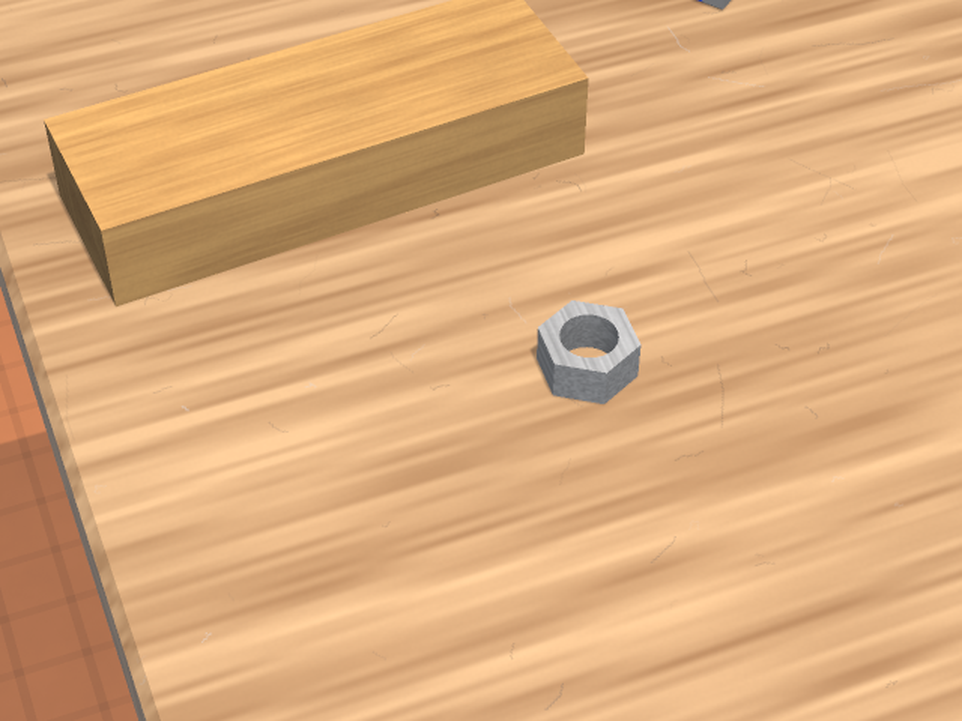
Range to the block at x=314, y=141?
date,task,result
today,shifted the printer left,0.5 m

0.357 m

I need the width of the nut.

0.018 m

